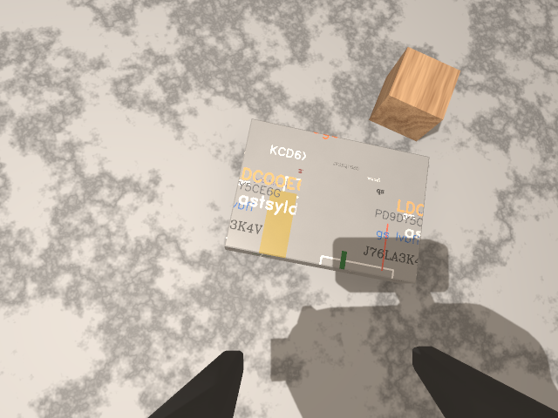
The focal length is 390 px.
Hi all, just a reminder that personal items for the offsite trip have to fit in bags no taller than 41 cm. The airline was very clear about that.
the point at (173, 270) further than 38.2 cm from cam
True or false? false
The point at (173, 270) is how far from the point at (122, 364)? It comes to 7.6 cm.
